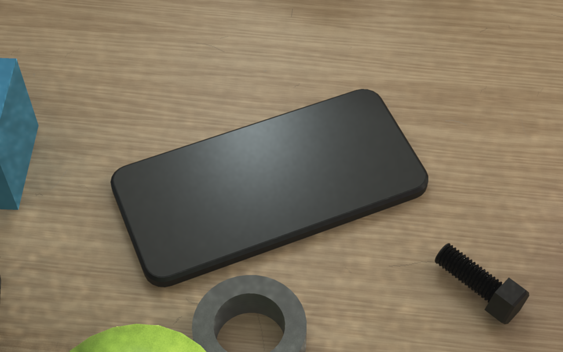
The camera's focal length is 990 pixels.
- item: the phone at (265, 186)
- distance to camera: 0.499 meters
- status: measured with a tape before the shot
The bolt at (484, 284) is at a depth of 0.46 meters.
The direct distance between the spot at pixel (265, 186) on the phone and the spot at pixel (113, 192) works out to 0.076 meters.
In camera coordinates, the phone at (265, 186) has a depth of 0.499 meters.
